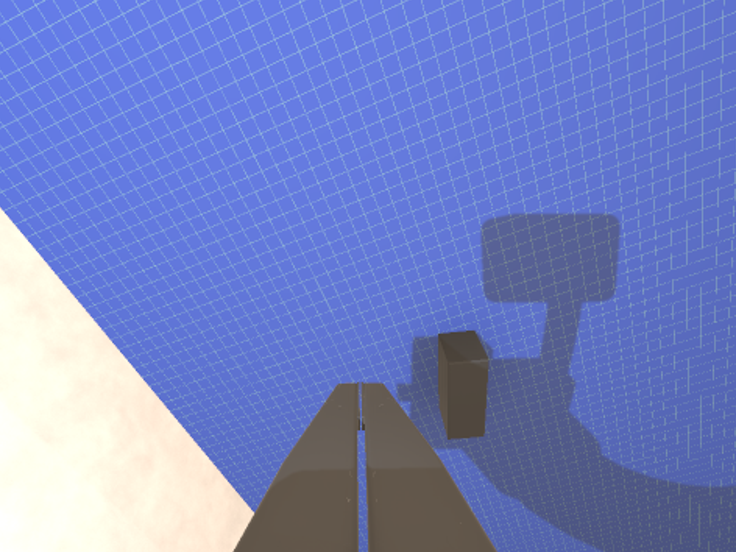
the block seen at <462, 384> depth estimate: 25.7 centimetres.
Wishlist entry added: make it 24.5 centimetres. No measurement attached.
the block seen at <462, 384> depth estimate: 25.7 centimetres.
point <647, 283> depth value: 26.9 centimetres.
